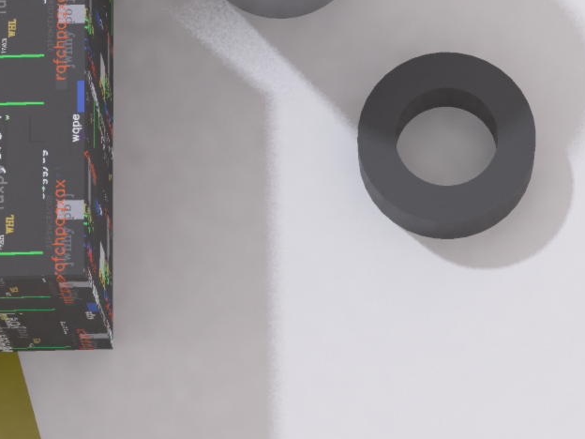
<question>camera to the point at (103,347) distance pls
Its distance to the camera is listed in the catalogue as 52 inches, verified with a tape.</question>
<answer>52 inches</answer>
